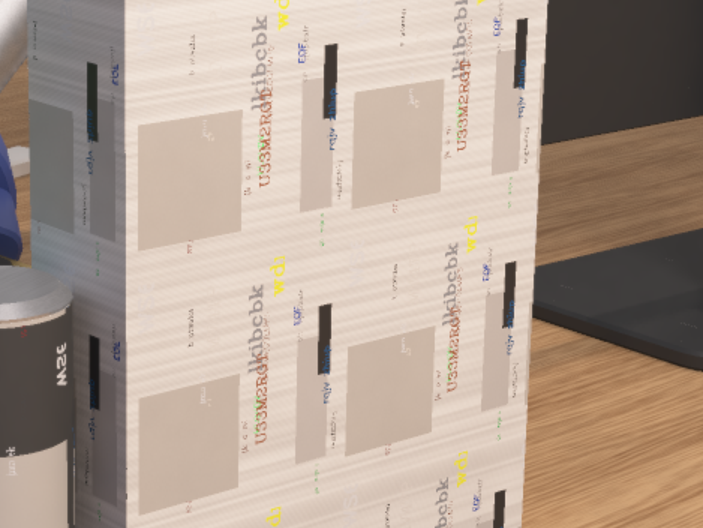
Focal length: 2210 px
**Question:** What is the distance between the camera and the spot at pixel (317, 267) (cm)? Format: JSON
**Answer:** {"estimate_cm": 74}

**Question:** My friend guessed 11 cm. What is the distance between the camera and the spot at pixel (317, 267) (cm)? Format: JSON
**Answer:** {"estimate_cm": 74}

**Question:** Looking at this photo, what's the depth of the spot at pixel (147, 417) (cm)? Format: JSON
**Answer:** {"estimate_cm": 70.5}

